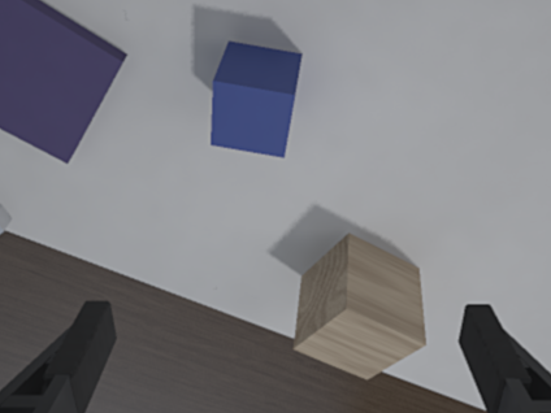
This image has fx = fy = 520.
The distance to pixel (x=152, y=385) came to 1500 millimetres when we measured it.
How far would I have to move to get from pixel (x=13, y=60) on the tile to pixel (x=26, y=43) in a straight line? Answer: 10 millimetres
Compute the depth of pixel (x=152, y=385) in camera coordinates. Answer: 1500 millimetres
